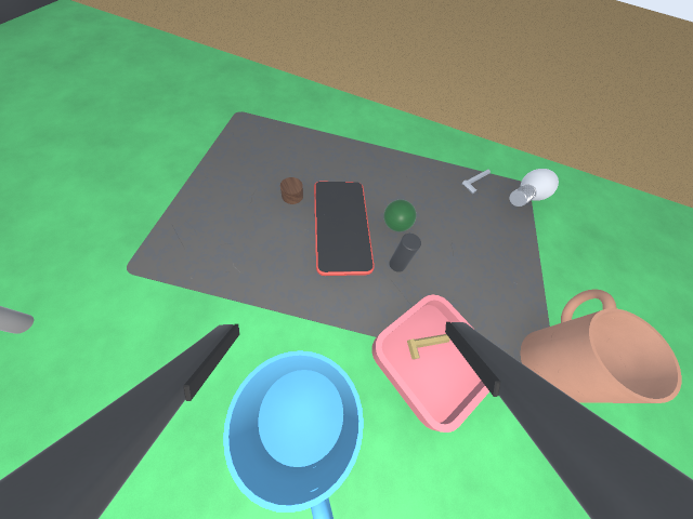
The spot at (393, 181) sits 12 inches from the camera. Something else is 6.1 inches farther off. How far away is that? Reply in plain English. That would be 18.1 inches.
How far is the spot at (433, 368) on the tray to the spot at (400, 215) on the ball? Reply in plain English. Straight line: 5.2 inches.
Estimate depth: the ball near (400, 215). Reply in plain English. 9.7 inches from the camera.
